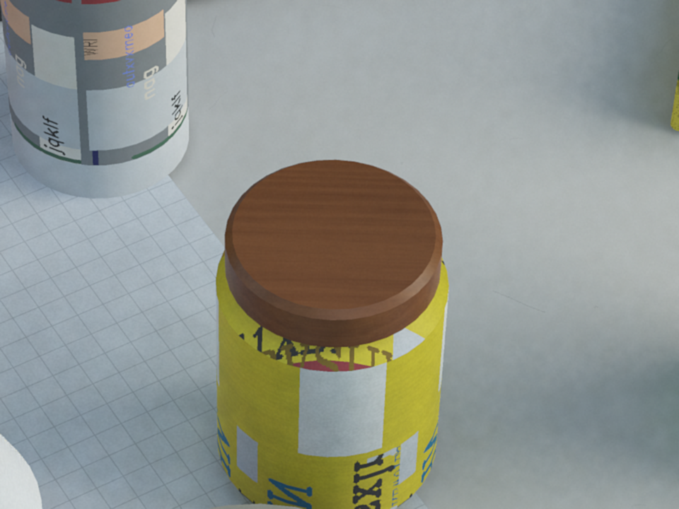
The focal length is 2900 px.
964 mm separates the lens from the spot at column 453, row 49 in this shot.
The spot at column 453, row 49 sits 964 mm from the camera.
